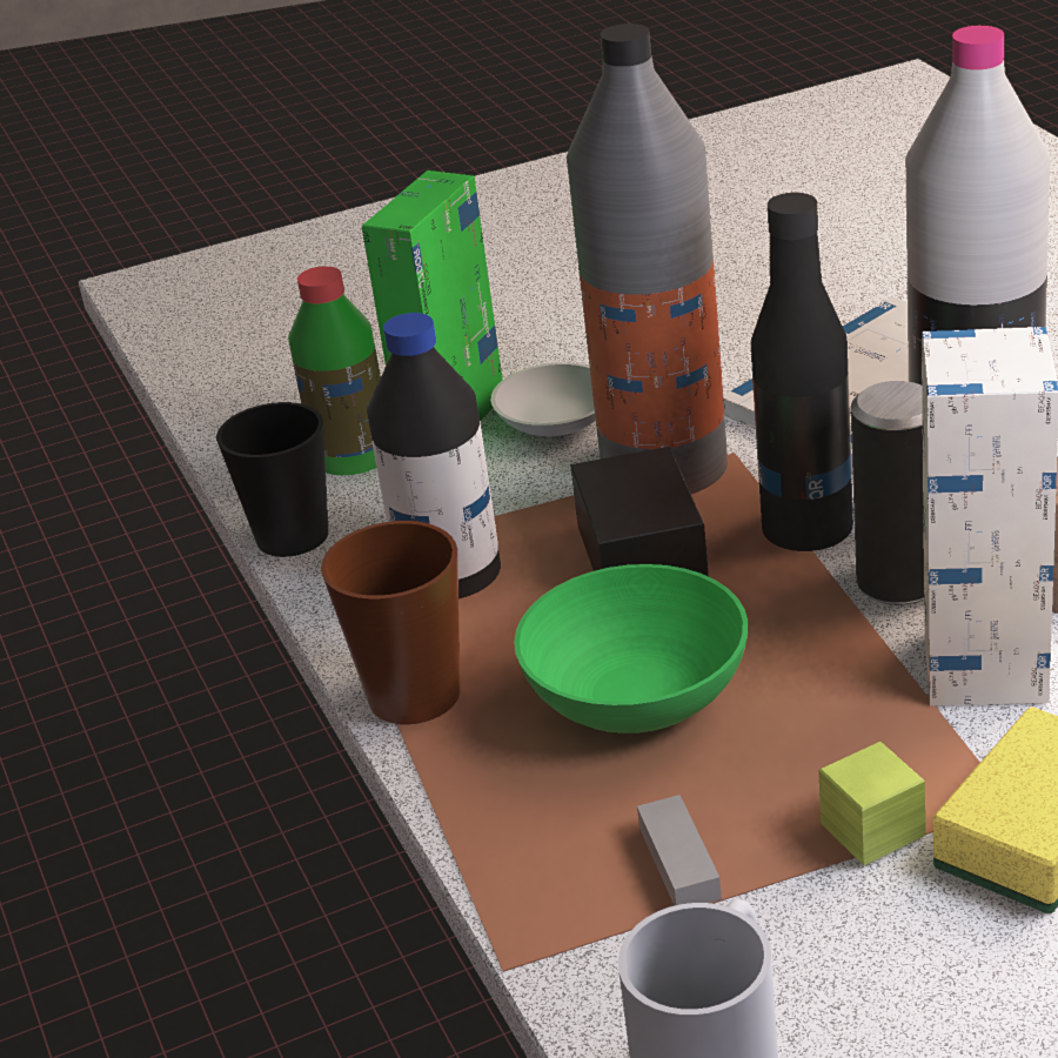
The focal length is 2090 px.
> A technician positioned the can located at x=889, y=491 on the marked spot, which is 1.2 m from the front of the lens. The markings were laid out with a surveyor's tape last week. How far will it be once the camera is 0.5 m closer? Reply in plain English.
That would be 0.7 m.
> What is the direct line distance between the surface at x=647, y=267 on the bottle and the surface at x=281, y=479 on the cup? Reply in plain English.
I get 0.26 m.
